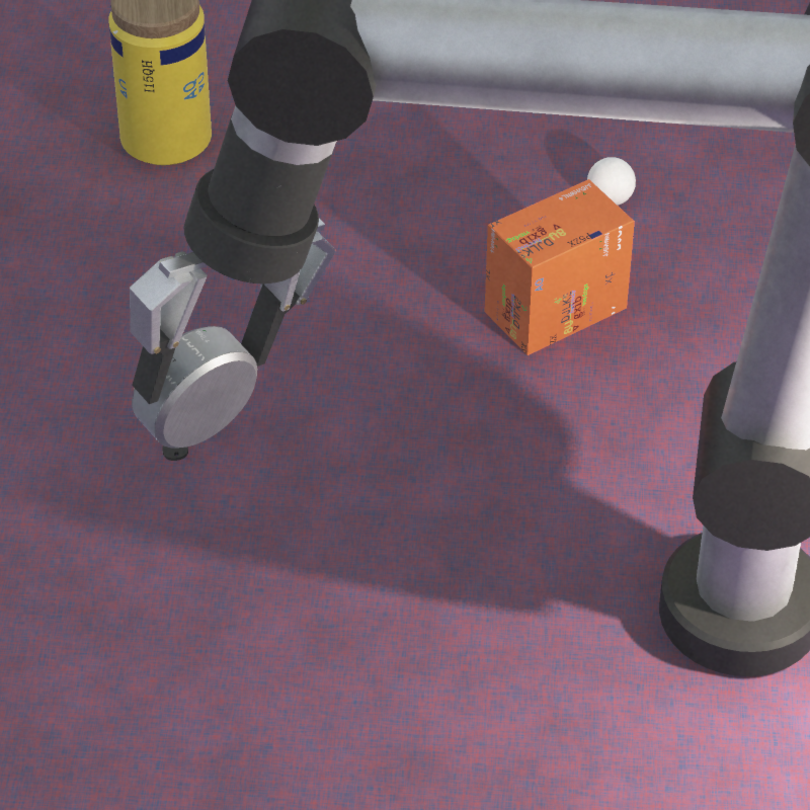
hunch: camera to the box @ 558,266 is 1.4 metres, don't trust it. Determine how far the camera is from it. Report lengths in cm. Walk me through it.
Physical size ≈ 12.9 cm
Edge pixels: (485, 300), (633, 230)
Size in pixels = sqrt((633 - 485)^2 + (300 - 230)^2) = 164 px
Focal length ≈ 2580 px
Depth = focal length * physical size / size in pixels = 2580 * 12.9 / 164 = 202.9 cm
